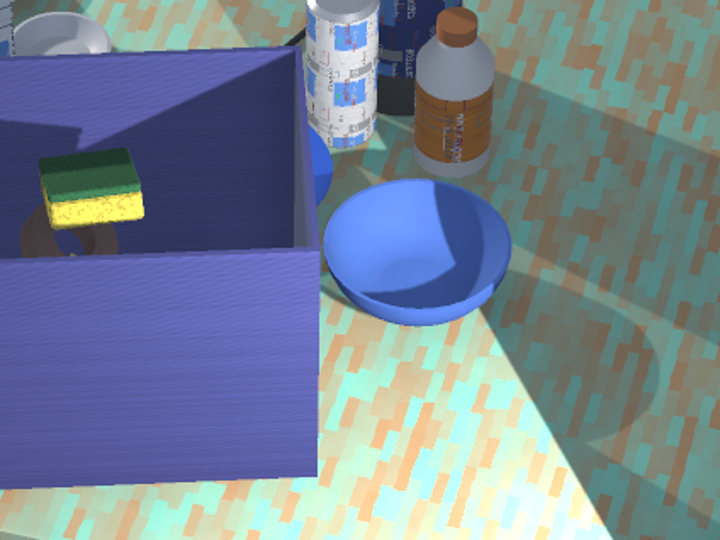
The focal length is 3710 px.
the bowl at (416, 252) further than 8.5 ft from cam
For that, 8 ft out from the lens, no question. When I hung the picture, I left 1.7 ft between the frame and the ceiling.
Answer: no
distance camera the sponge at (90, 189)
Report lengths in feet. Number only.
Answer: 7.2
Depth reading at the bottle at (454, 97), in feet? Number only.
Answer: 8
